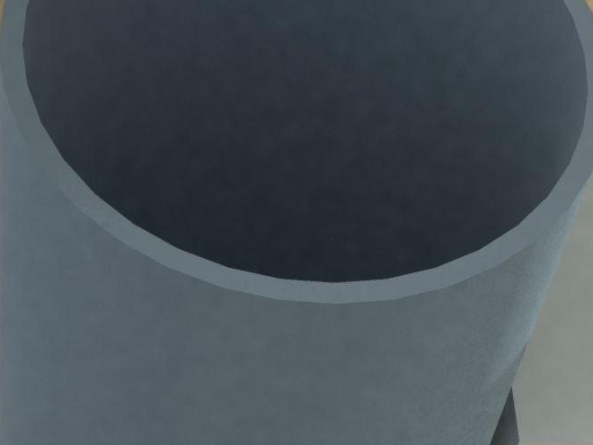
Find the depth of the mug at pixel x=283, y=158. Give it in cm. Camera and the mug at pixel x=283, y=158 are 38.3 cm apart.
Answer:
38.3
